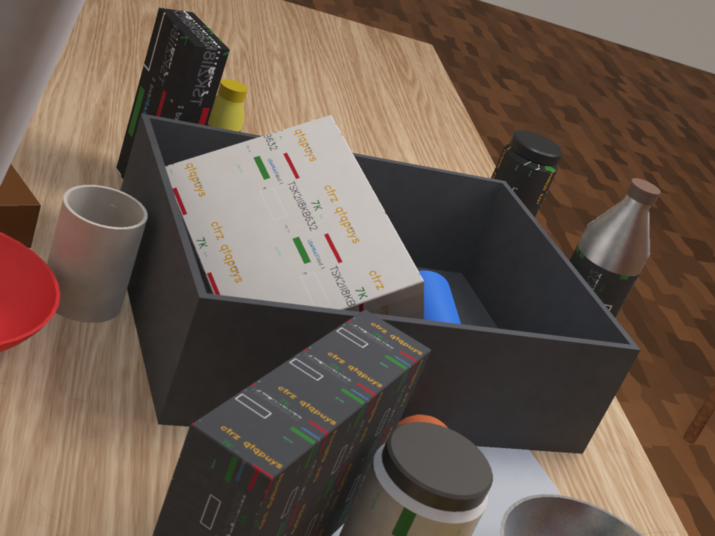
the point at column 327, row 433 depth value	674 mm
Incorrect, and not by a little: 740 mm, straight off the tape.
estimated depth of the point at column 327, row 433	740 mm
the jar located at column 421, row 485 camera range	802 mm
